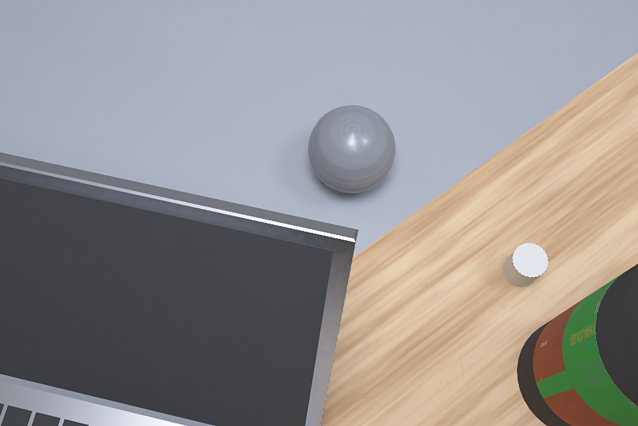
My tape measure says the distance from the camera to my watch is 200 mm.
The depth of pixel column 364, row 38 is 572 mm.
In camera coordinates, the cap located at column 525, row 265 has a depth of 483 mm.
